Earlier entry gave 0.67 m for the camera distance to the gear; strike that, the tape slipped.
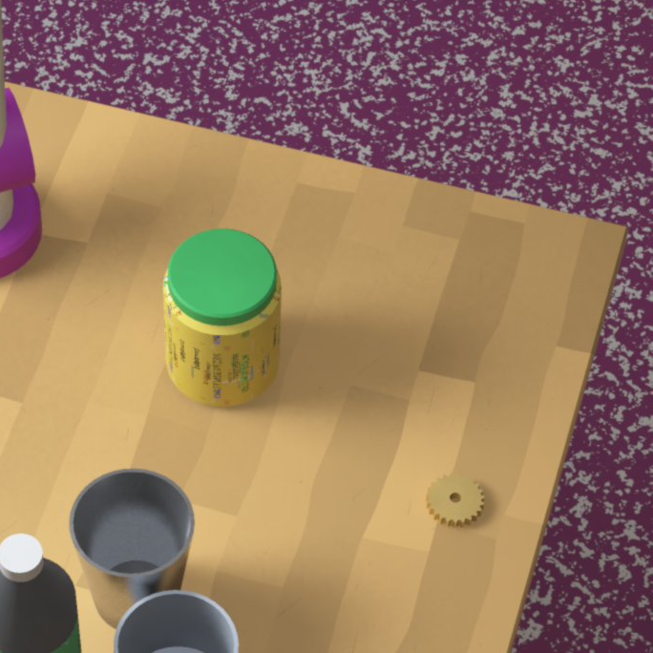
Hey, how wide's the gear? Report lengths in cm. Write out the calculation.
Distance from the camera ≈ 214.6 cm
Edge pixels: (426, 496), (483, 504)
Size in the image = sqrt((483 - 426)^2 + (504 - 496)^2) = 58 px
Focal length ≈ 2830 px
Physical size = distance from the camera * size in the image / focal length = 214.6 * 58 / 2830 = 4.4 cm
